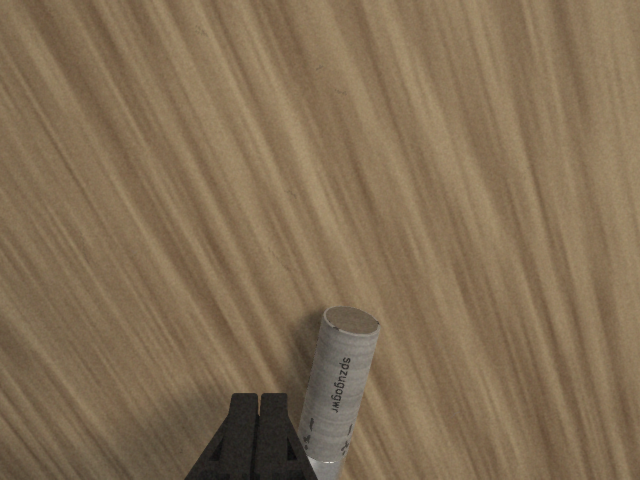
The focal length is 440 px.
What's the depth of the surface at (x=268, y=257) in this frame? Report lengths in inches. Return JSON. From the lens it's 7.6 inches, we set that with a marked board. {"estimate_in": 7.6}
